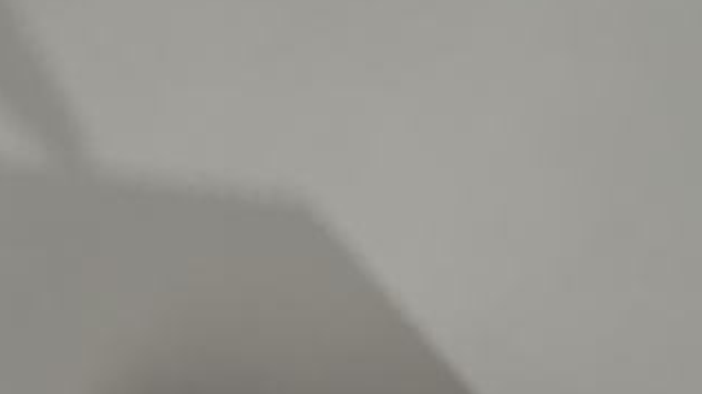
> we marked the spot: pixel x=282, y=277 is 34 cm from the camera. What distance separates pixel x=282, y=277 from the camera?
34 cm
